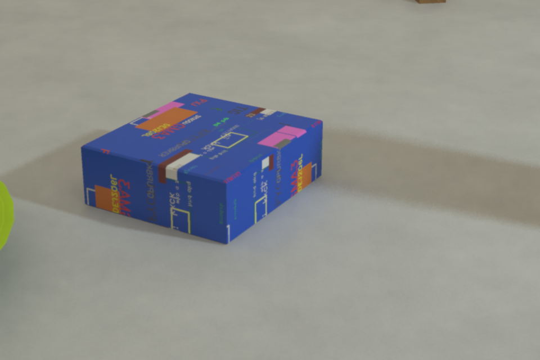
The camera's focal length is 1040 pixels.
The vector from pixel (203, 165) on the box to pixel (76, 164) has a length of 9.4 centimeters.
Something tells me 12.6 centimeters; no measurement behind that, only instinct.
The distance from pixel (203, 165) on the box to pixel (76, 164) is 9.4 centimeters.
